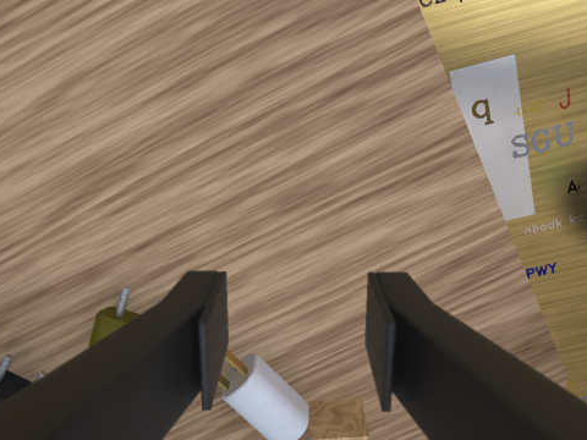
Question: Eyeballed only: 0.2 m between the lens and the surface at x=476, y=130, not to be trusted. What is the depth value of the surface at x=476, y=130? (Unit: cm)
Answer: 24.7cm.

